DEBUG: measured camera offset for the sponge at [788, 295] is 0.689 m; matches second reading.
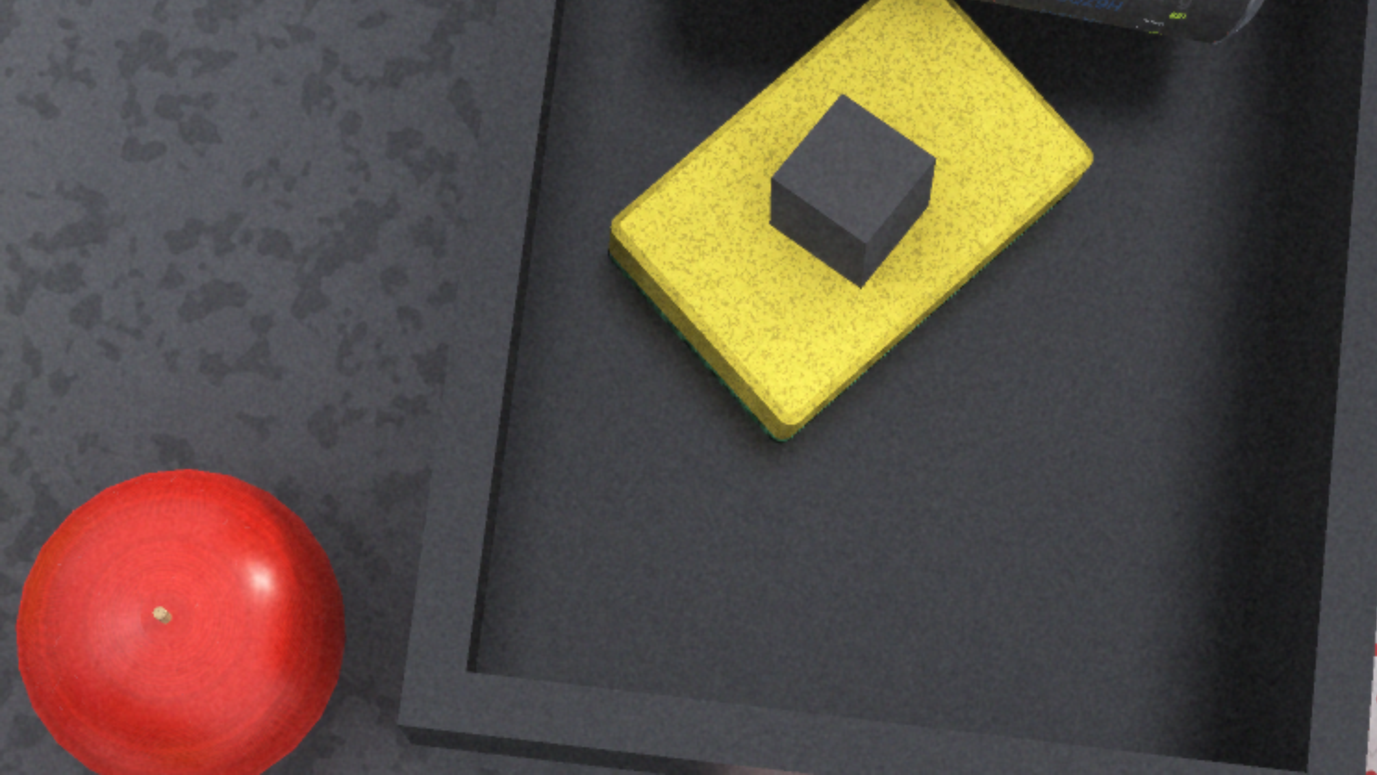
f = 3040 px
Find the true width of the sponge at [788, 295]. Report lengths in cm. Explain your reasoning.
Depth = 68.9 cm (from the question)
Opposite edges: (757, 99), (939, 306)
Span in pixels = sqrt((939 - 757)^2 + (306 - 99)^2) = 276 px
Actual span = depth * span in pixels / focal length = 68.9 * 276 / 3040 = 6.3 cm
